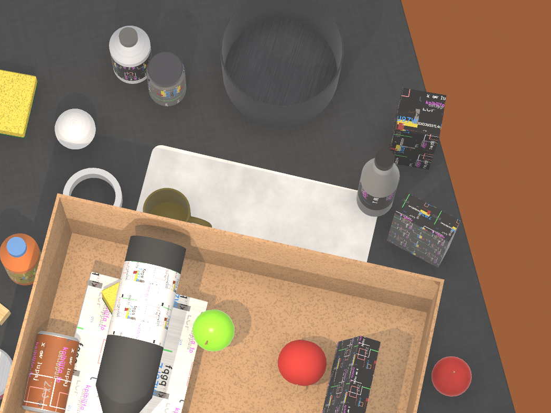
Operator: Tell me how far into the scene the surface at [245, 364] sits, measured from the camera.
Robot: 3.06 m
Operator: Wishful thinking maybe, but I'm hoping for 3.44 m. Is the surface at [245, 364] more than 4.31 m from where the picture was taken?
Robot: no
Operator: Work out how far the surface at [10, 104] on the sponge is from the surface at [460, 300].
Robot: 0.8 m
